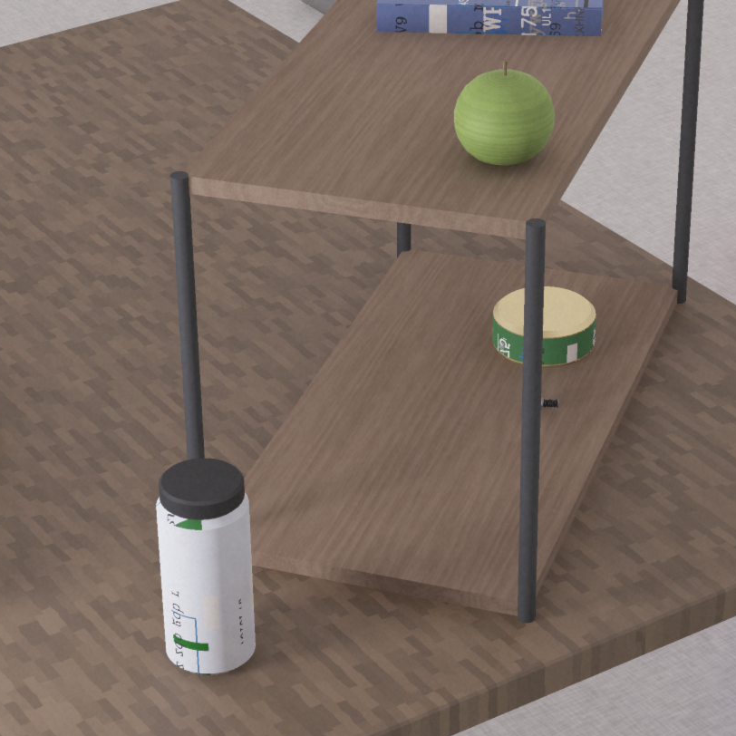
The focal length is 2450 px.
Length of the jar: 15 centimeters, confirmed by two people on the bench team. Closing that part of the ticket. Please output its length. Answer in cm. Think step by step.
Real span ≈ 15.0 cm (given)
So the length is 15.0 cm.
